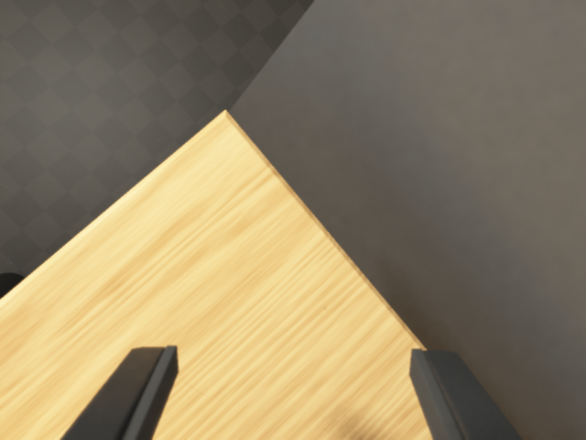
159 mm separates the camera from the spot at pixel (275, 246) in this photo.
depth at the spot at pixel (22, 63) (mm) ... 825
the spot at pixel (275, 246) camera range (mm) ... 159
